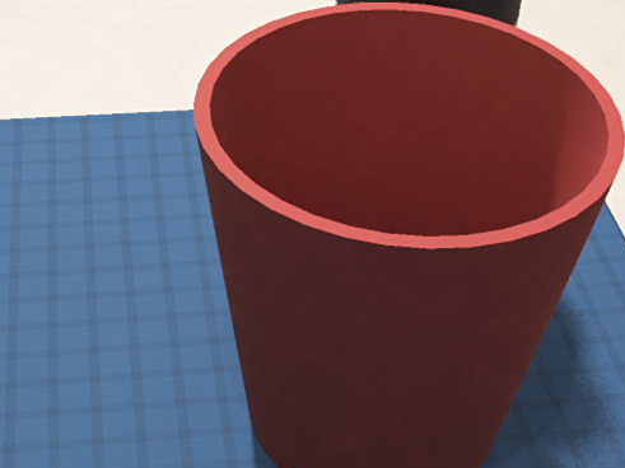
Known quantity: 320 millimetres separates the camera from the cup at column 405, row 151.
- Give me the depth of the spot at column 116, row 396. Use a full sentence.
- In camera coordinates, the spot at column 116, row 396 has a depth of 326 millimetres.
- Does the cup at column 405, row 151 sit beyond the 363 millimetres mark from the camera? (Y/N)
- N.
